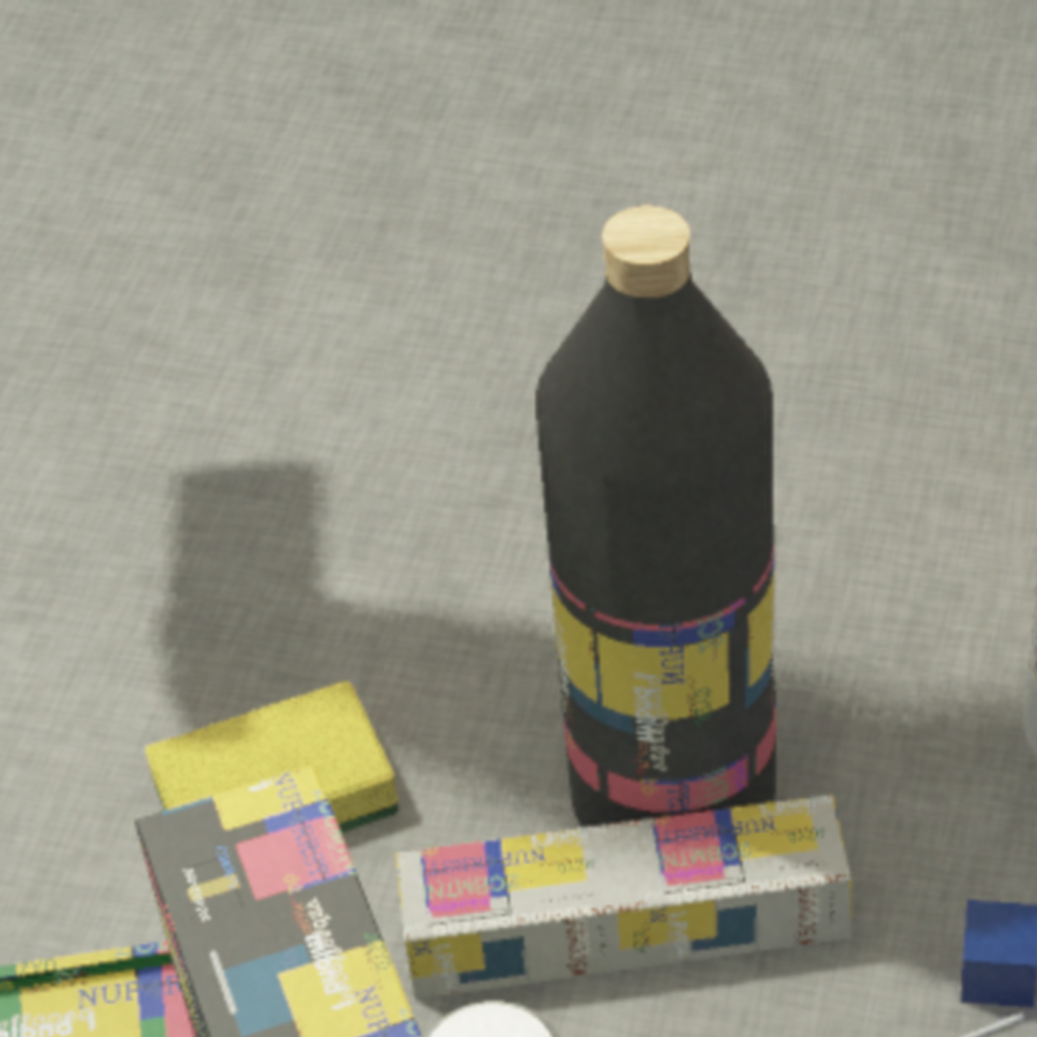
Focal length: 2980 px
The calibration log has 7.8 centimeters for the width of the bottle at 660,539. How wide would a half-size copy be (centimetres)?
3.9 centimeters

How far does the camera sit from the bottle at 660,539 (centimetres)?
around 100.3 centimeters

